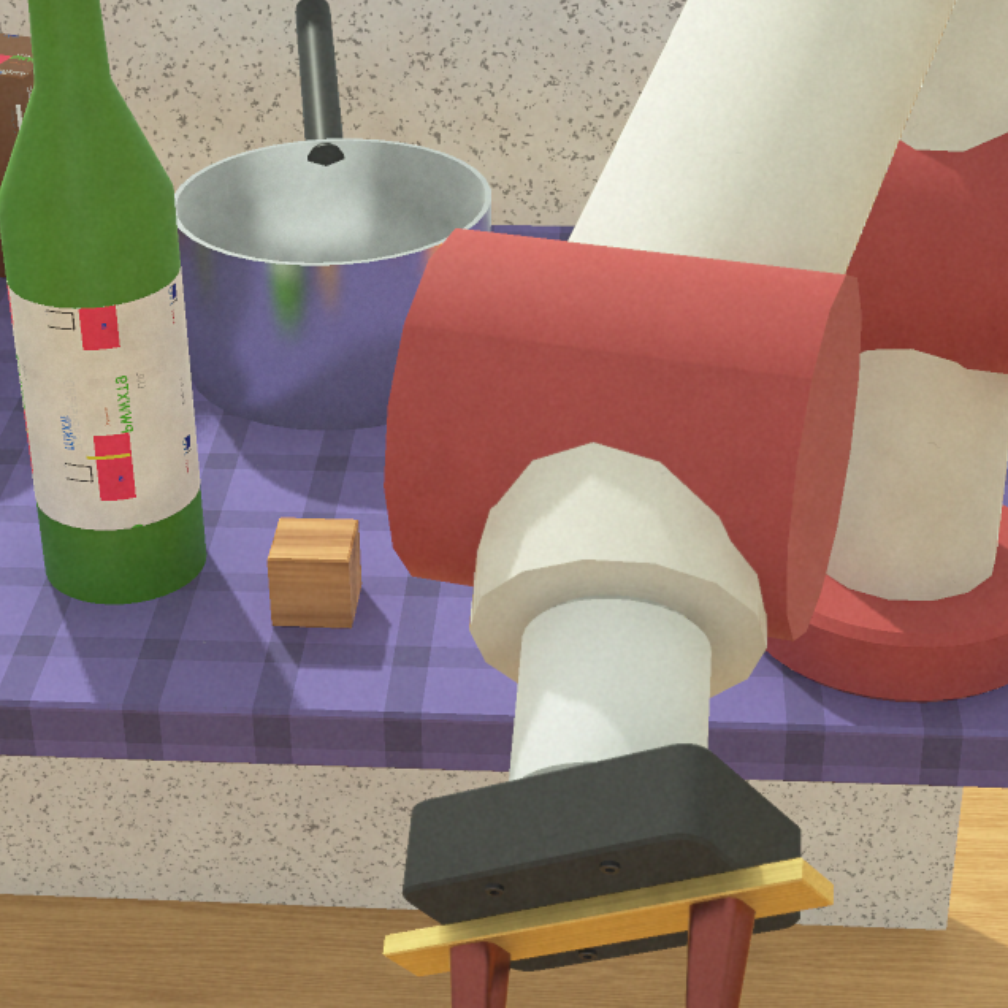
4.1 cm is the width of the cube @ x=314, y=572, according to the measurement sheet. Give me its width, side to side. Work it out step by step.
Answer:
Physical size = 4.1 cm (from the question)
So the width is 4.1 cm.
